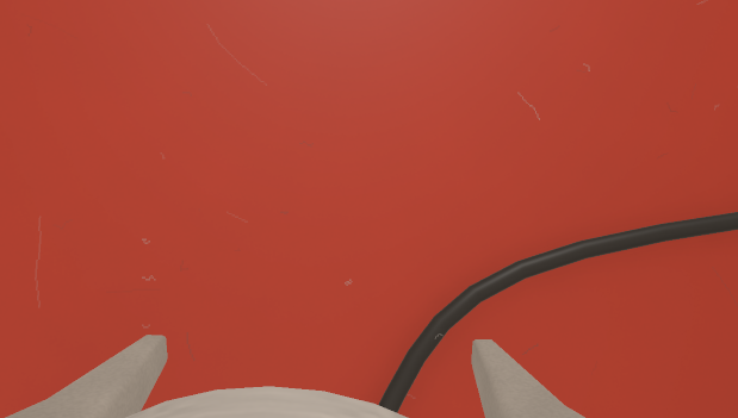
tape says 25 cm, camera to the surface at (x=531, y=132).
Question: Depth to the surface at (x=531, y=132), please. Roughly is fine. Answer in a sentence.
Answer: That's 25 cm.

